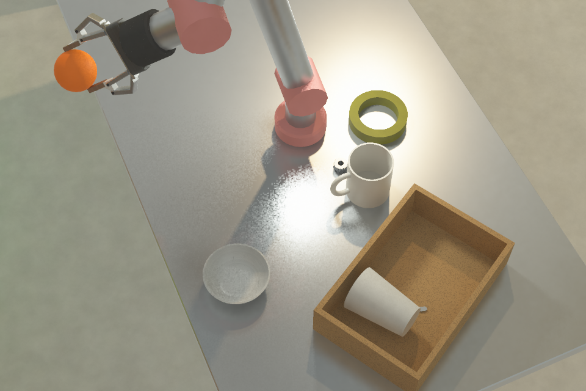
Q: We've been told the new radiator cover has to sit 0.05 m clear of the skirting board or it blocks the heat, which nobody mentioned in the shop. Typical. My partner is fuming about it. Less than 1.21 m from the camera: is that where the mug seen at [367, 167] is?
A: No.
